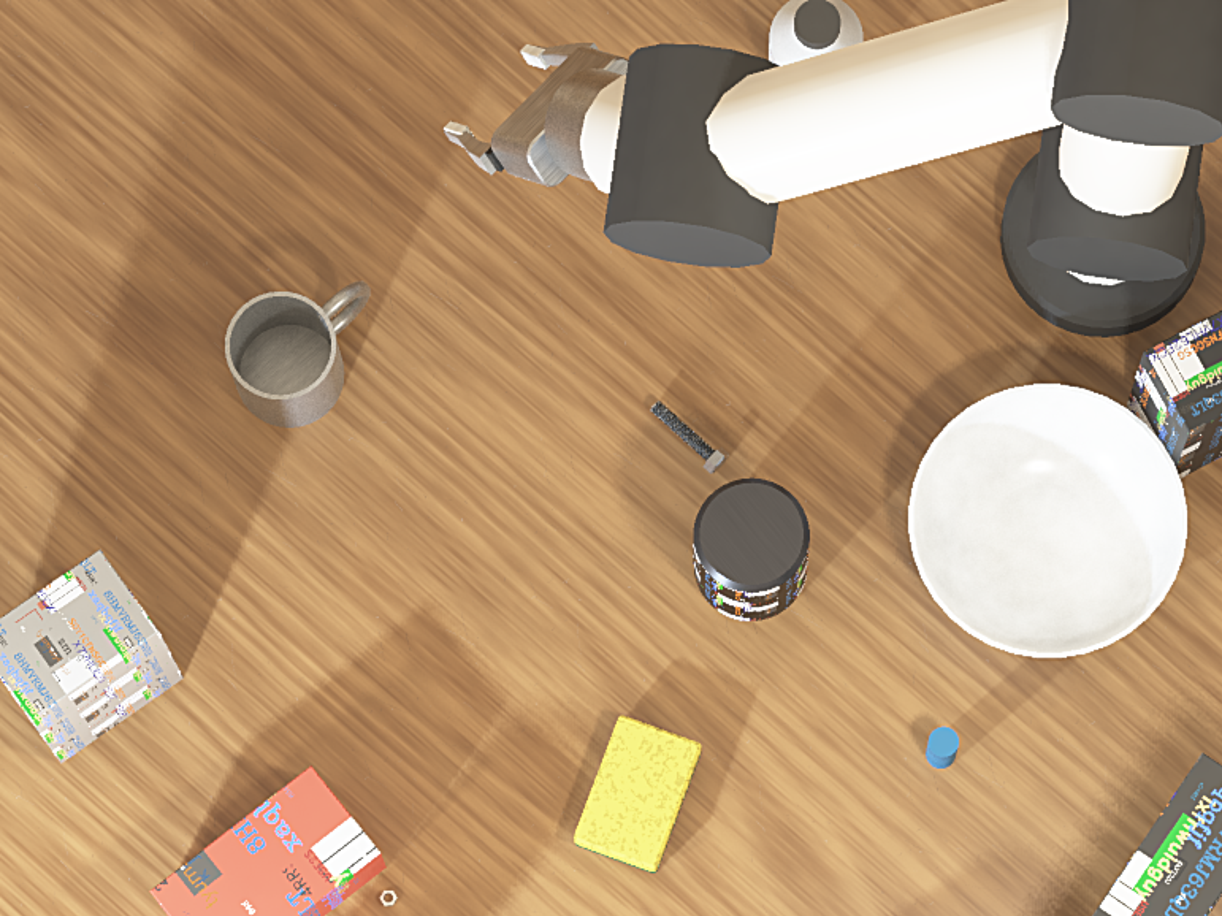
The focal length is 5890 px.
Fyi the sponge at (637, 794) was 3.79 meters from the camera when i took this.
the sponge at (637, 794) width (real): 0.06 meters
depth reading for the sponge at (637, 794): 3.79 meters
